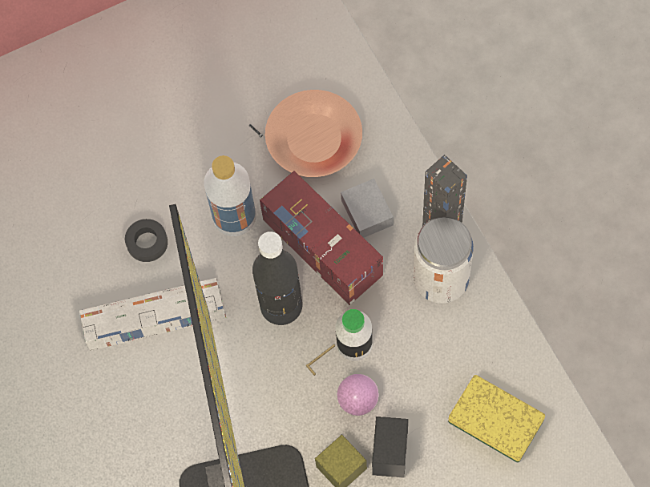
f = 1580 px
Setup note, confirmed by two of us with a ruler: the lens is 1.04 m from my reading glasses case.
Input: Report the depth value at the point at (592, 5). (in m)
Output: 3.47 m.
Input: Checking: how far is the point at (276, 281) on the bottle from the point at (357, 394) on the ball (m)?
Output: 0.19 m.
